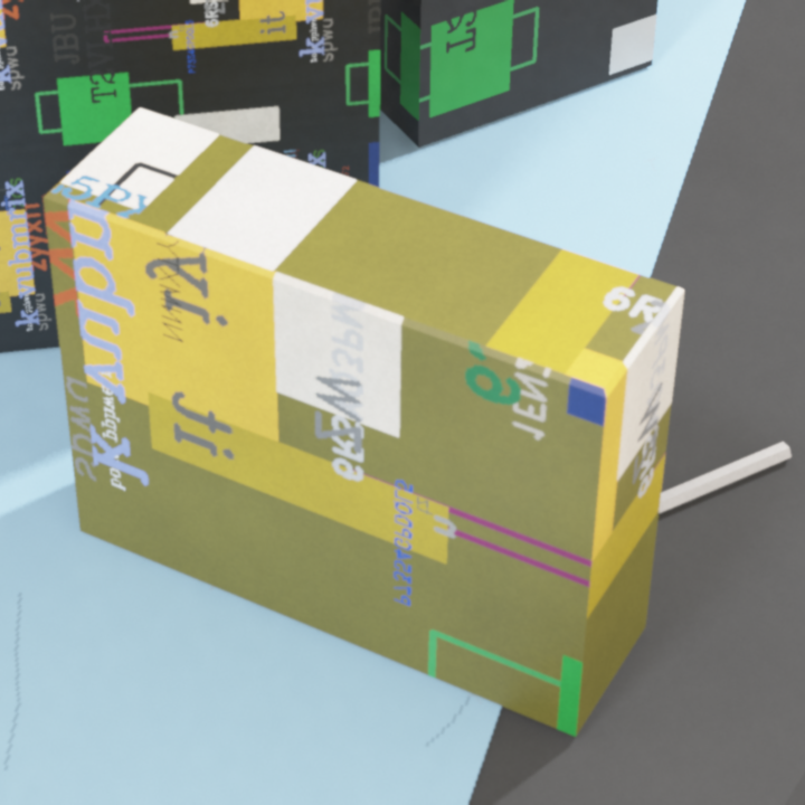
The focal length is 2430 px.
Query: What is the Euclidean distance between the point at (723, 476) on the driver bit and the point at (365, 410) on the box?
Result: 3.5 inches
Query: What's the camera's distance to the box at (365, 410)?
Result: 13.9 inches
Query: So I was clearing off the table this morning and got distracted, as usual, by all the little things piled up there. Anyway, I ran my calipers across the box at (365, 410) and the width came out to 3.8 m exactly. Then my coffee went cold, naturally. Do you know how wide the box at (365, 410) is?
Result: About 3.8 inches, going by the photo. Is 3.8 m a typo?
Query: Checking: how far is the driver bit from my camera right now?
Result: 16.3 inches
